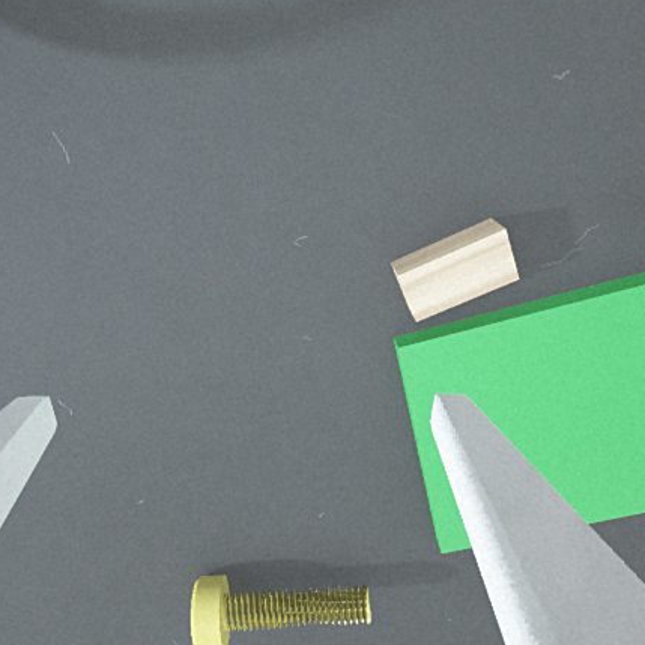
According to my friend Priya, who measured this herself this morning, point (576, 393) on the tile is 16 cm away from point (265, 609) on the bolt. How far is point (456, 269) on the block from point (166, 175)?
Approximately 9.4 cm
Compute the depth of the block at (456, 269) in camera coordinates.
Approximately 16.8 cm
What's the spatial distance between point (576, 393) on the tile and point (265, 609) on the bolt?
16 cm
